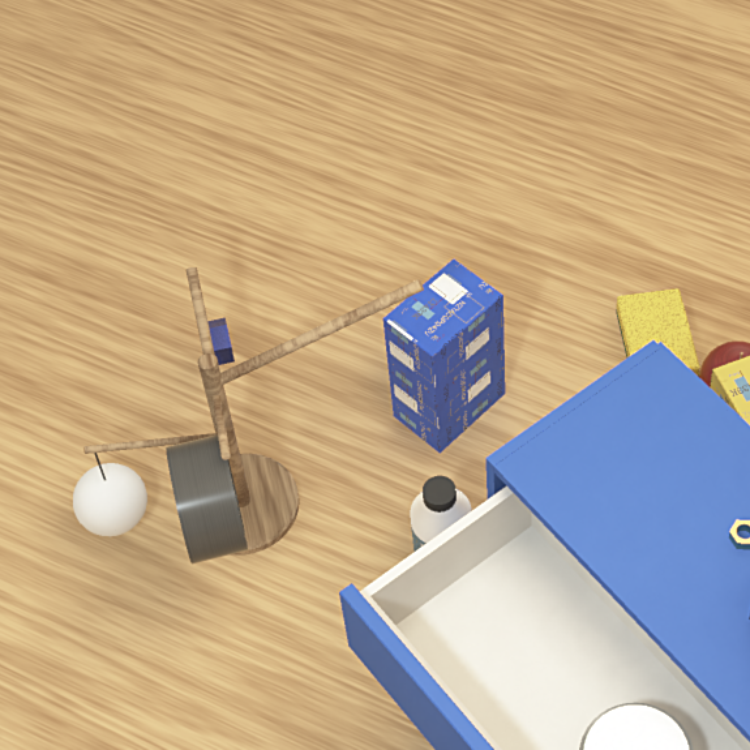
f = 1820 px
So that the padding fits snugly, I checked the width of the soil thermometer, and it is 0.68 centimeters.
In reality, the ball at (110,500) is 6 centimeters wide.
